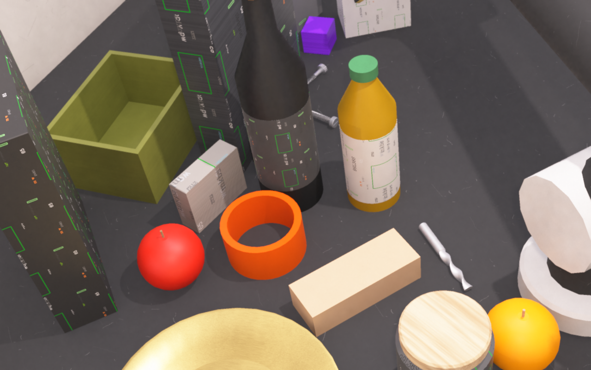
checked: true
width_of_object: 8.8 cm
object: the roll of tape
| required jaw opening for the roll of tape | 8.8 cm |
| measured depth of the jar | 67.8 cm |
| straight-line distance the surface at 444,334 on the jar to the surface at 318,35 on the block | 56.8 cm |
